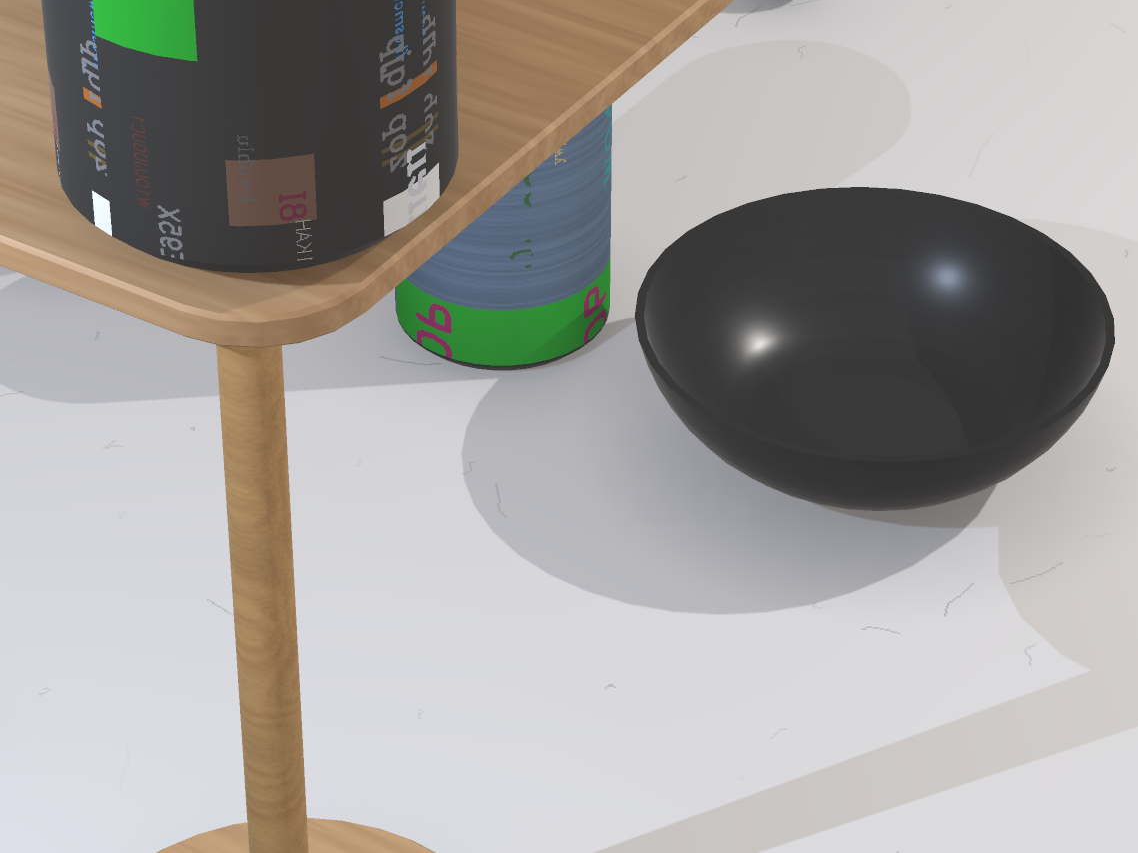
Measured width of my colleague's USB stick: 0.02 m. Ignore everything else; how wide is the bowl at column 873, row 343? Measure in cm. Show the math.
Distance ≈ 120.4 cm
Edge pixels: (642, 349), (1112, 349)
Apparent span = 1112 - 642 = 470 px
Focal length ≈ 3760 px
Physical span = distance * apparent span / focal length = 120.4 * 470 / 3760 = 15.1 cm
